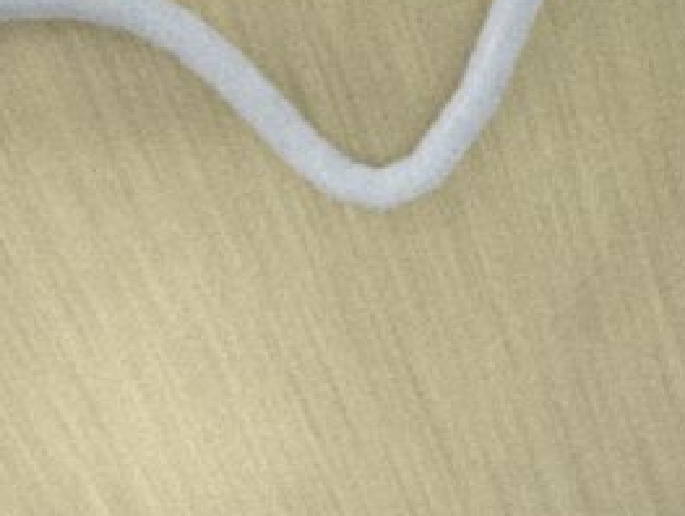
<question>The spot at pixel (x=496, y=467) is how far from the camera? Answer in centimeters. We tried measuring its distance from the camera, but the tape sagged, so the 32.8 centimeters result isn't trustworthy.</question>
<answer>15.4 centimeters.</answer>
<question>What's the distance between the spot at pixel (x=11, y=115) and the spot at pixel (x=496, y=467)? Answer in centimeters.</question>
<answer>10.7 centimeters.</answer>
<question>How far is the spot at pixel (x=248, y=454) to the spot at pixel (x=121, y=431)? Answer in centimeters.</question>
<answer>2.4 centimeters.</answer>
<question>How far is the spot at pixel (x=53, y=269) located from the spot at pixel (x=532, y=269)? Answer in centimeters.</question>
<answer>8.4 centimeters.</answer>
